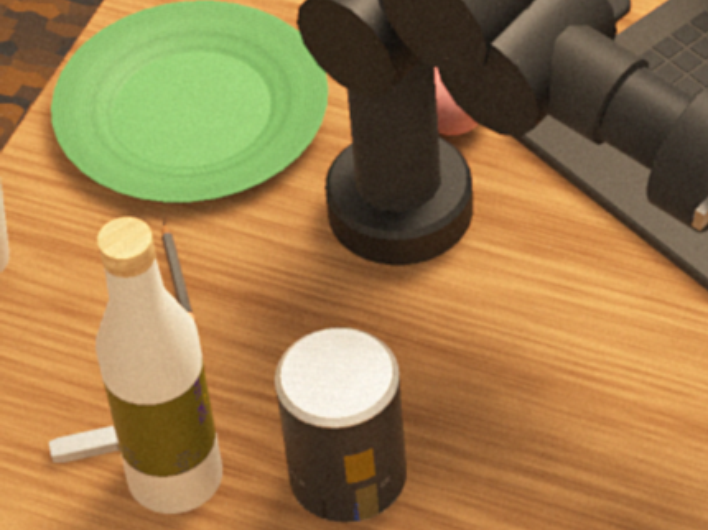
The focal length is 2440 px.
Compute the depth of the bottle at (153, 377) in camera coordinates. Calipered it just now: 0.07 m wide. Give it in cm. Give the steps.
Real span ≈ 7.0 cm (given)
Edge pixels: (102, 374), (199, 355)
Span in pixels = √((199 - 102)² + (374 - 355)²) = 99 px
Distance from the camera = focal length × real span / span in pixels = 2440 × 7.0 / 99 = 172.5 cm
